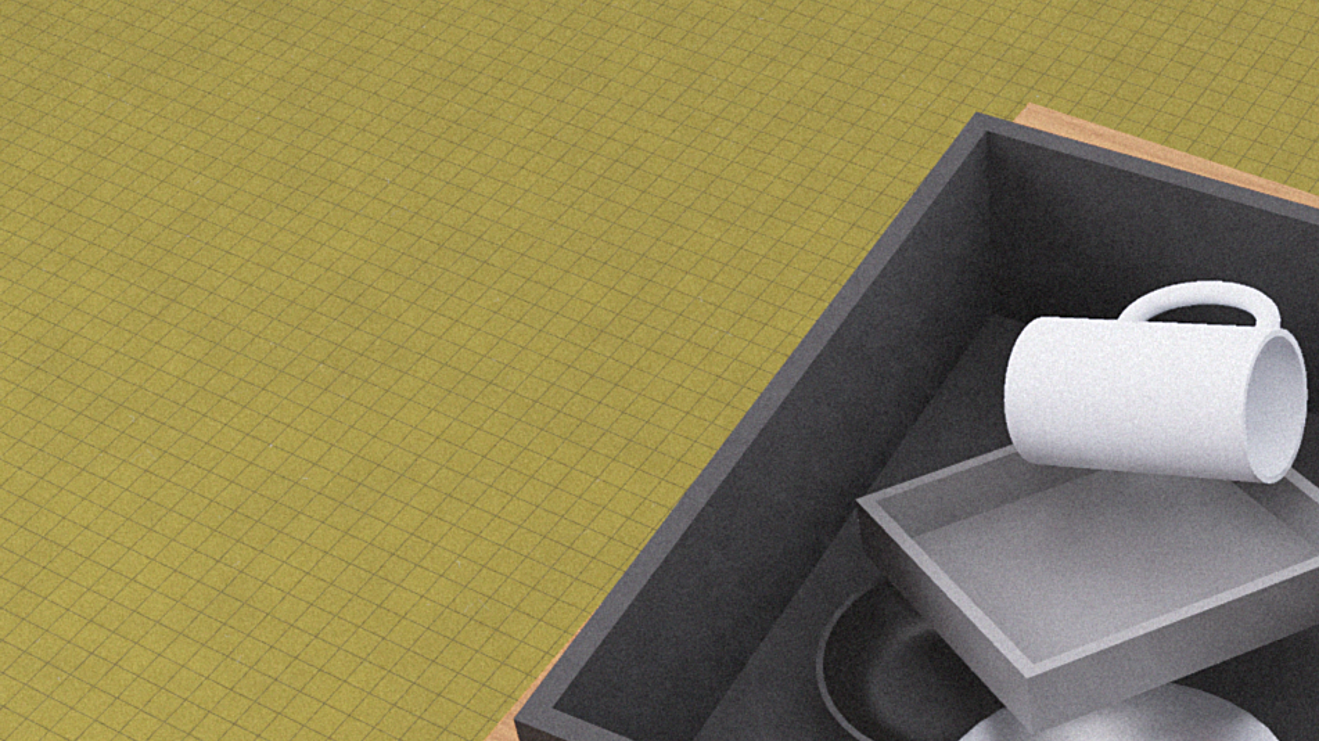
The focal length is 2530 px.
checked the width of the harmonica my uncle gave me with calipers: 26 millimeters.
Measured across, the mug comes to 129 millimeters.
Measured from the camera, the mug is 1065 millimeters away.
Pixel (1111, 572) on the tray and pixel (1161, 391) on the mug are 87 millimeters apart.
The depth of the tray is 1102 millimeters.
